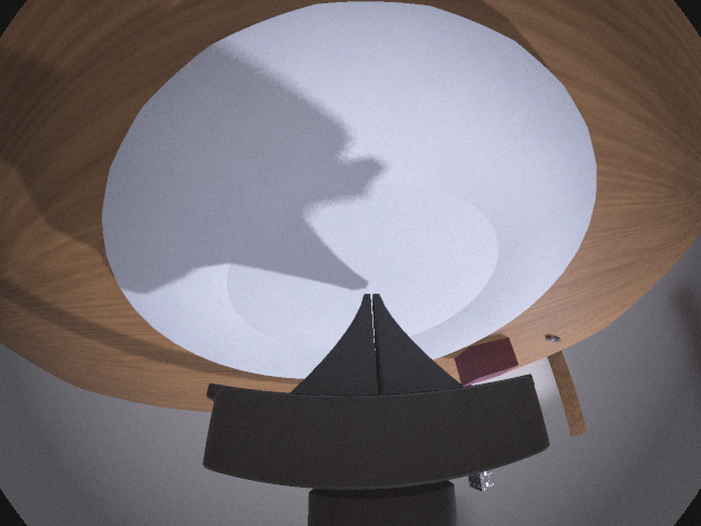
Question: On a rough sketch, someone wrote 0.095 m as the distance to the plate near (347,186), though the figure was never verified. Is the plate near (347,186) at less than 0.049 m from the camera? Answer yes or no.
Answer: No

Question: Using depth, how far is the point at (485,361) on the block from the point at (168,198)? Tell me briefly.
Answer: roughly 0.3 m

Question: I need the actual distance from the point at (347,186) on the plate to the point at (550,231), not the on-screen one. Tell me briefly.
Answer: approx 0.095 m

